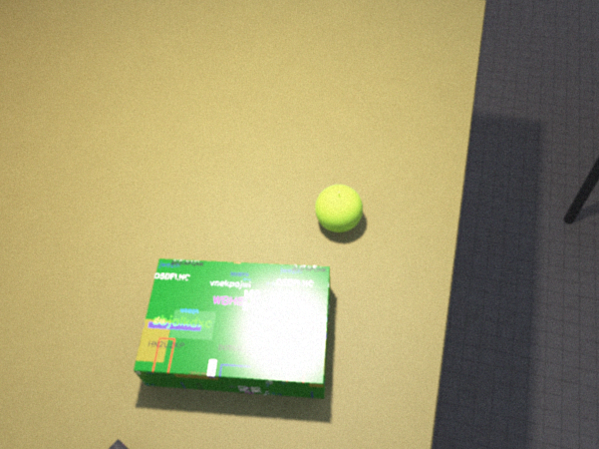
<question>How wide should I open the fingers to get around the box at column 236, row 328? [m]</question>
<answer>0.164 m</answer>
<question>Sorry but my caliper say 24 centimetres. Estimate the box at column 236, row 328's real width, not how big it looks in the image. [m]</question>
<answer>0.24 m</answer>
